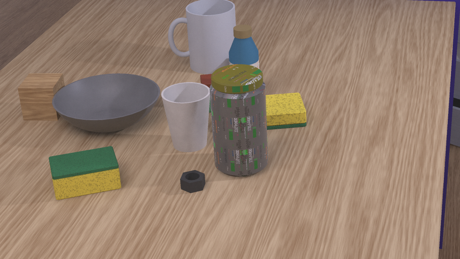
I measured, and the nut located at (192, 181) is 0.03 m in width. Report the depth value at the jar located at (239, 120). 1.05 m
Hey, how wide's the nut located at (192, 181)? 0.03 m
